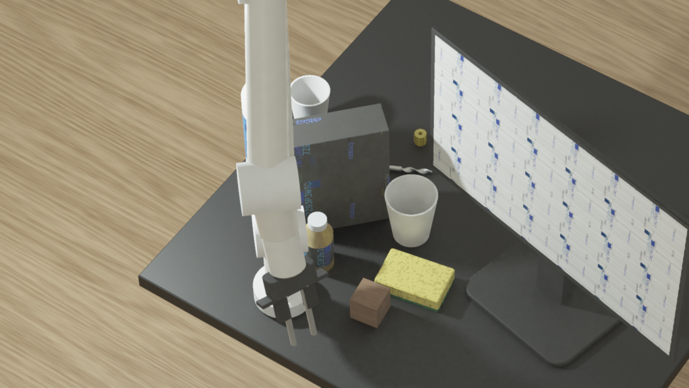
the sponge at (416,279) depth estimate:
385cm
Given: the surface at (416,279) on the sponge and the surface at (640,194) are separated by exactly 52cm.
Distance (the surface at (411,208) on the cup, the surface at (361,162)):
15cm
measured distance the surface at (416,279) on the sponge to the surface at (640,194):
52cm
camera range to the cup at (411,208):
395cm
